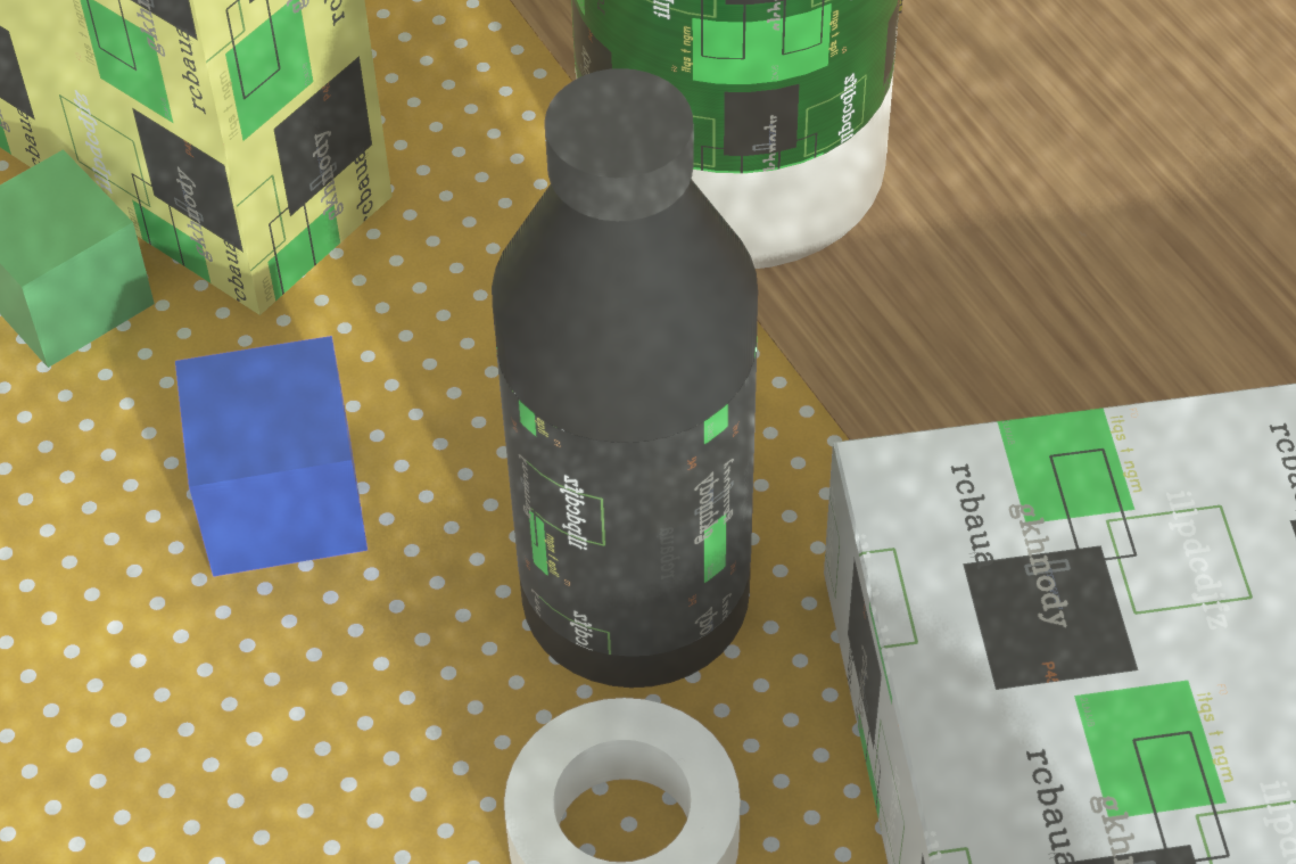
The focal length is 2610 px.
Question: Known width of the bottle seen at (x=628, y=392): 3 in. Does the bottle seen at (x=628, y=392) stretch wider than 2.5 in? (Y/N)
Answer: Y.

